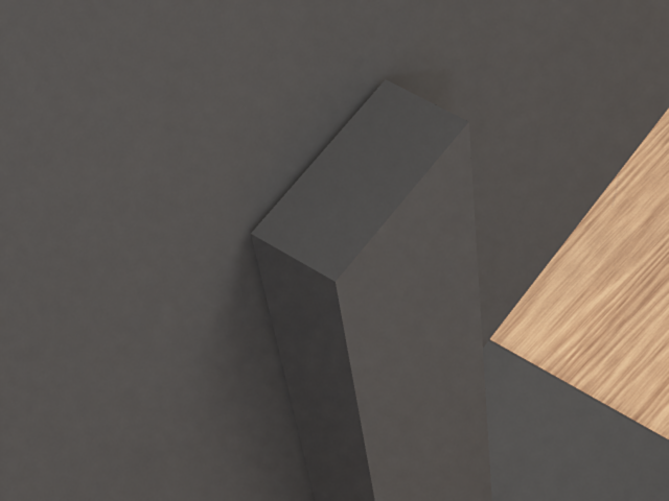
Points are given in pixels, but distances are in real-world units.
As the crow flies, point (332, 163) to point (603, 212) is 0.34 m.
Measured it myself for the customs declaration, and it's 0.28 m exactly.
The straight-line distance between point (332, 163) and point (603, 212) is 0.28 m.
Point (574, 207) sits 0.52 m from the camera.
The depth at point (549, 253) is 0.52 m.
